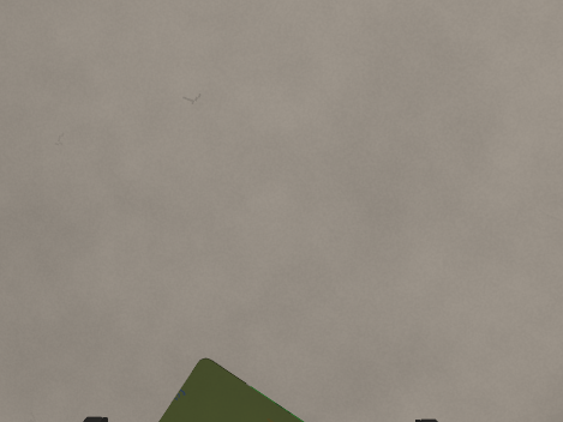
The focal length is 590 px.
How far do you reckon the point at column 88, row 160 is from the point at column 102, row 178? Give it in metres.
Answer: 0.007 meters
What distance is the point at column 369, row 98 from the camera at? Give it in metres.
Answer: 0.178 meters
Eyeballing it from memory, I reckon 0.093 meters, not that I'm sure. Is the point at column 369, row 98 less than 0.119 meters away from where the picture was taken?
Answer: No
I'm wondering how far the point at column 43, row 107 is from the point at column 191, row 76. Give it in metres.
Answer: 0.049 meters
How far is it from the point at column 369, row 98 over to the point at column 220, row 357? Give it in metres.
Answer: 0.095 meters
